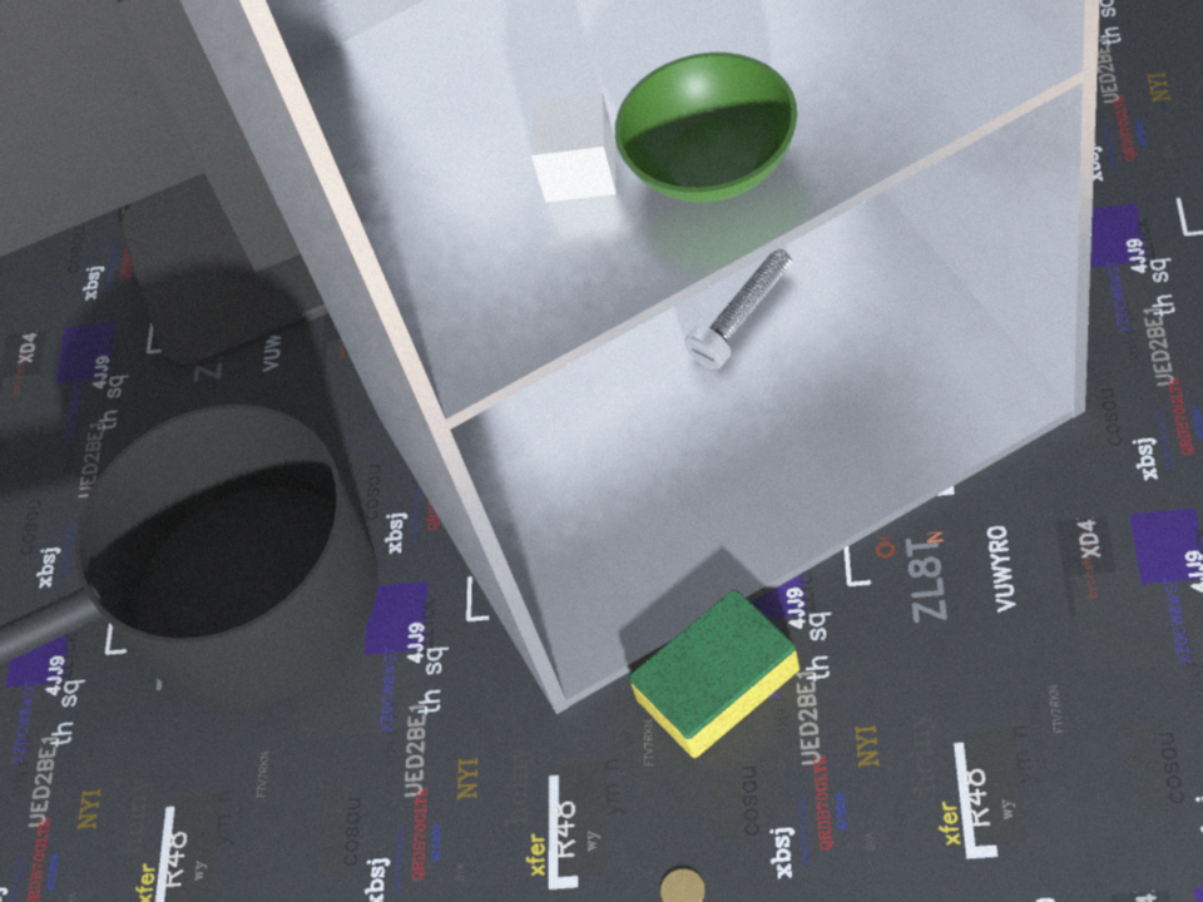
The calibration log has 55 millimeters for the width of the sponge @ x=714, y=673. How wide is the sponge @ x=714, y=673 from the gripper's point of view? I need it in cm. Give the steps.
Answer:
Physical span ≈ 5.5 cm (given)
Answer: 5.5 cm
